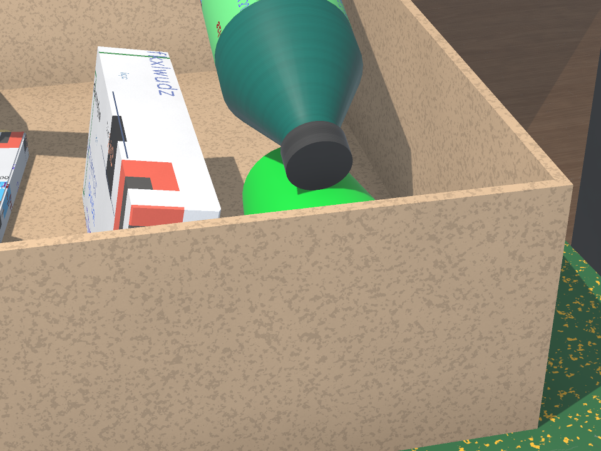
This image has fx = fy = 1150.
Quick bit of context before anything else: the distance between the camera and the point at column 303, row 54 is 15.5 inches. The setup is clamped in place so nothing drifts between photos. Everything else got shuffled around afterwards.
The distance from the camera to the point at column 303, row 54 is 15.5 inches.
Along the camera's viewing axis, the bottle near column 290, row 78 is 15.4 inches out.
